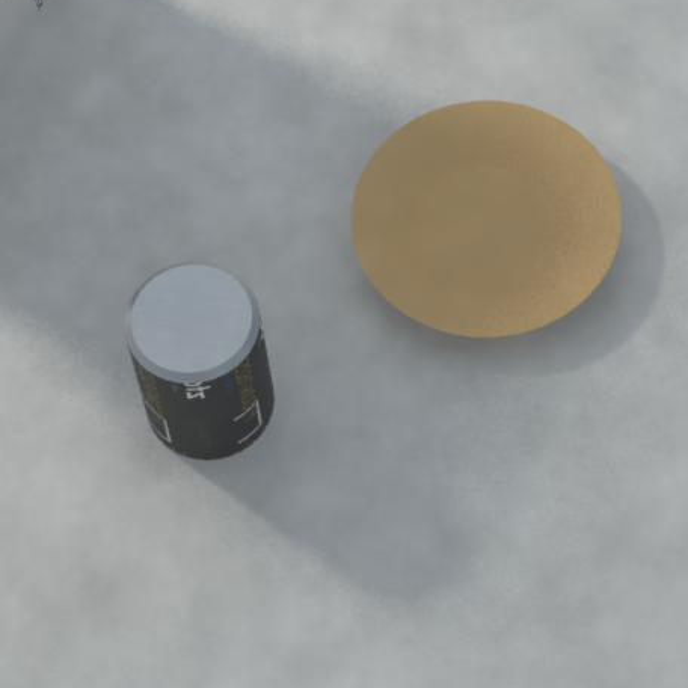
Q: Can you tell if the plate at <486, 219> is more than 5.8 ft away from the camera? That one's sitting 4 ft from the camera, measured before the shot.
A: No
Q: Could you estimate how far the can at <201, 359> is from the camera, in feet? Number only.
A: 3.6
